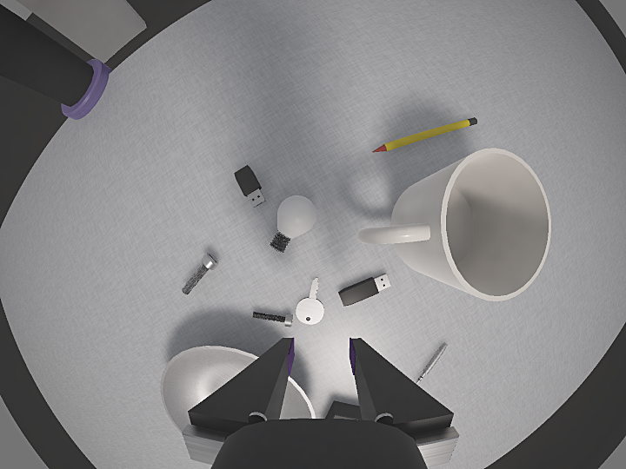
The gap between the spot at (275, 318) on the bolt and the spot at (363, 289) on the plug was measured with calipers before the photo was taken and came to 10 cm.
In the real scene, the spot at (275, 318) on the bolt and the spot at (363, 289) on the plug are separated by 10 cm, point to point.
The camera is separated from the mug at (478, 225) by 26 cm.
